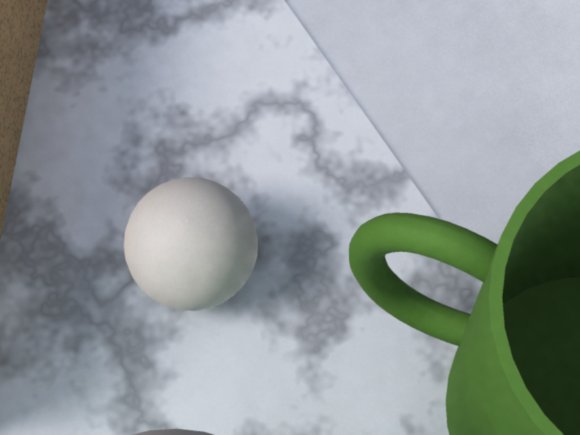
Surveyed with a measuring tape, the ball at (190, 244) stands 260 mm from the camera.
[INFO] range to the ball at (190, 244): 260 mm
